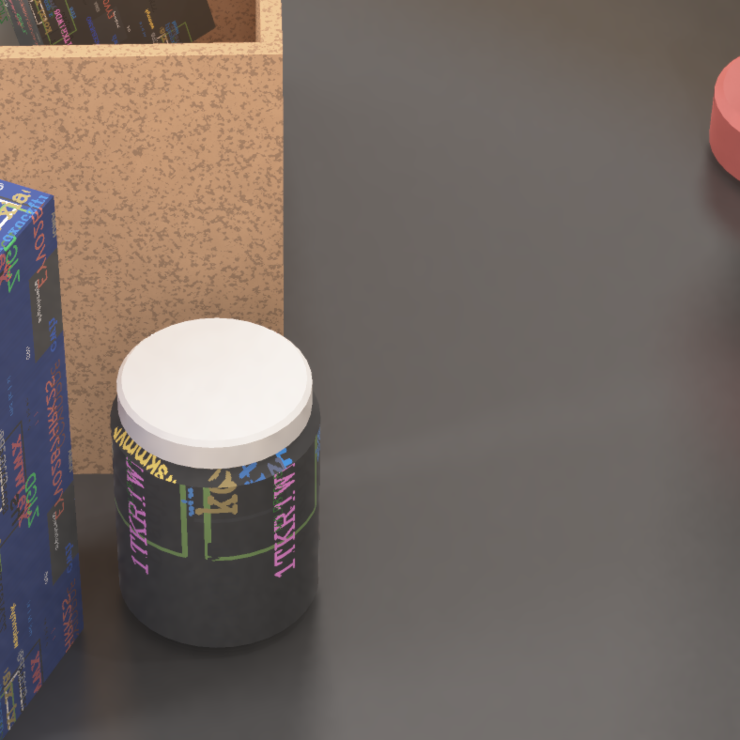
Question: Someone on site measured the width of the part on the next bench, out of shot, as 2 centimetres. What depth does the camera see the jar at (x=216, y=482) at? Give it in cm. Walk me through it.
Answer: Real span ≈ 8.1 cm
Opposite edges: (114, 483), (319, 483)
Apparent span = 319 - 114 = 205 px
Focal length ≈ 2860 px
Distance from the camera = focal length · real span / apparent span = 2860 · 8.1 / 205 = 113.0 cm
